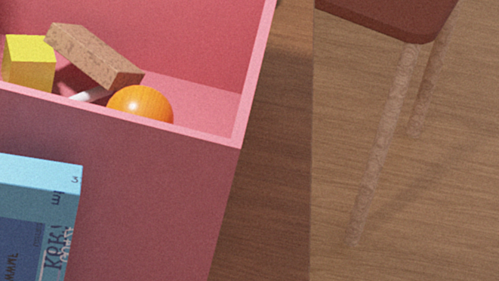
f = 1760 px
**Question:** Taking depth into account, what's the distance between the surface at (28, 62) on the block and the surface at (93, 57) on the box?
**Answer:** 0.06 m.

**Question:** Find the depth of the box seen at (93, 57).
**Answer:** 1.75 m.

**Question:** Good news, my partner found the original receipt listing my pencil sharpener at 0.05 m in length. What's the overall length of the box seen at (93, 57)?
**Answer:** 0.1 m.

